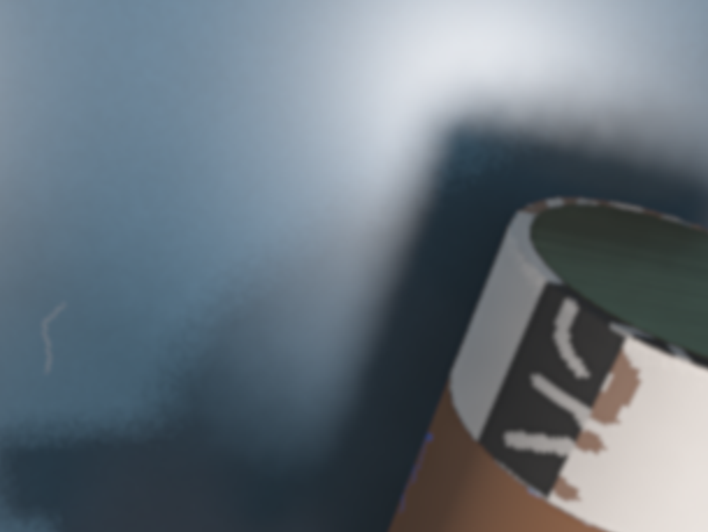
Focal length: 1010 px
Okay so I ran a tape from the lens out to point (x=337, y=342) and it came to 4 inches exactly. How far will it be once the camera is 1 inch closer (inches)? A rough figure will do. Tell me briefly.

It works out to 3 inches.

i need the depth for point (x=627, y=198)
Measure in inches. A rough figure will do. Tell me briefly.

Depth: 4 inches.

